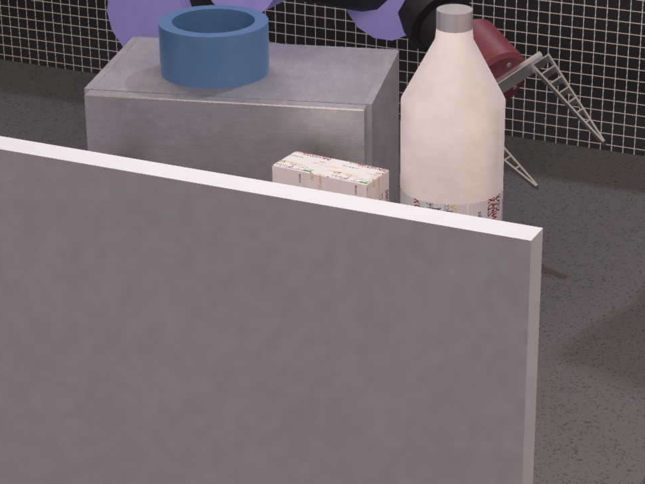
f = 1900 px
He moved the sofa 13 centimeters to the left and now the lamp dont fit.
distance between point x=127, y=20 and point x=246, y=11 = 24 centimeters
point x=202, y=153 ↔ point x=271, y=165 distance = 6 centimeters
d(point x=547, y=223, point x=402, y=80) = 47 centimeters
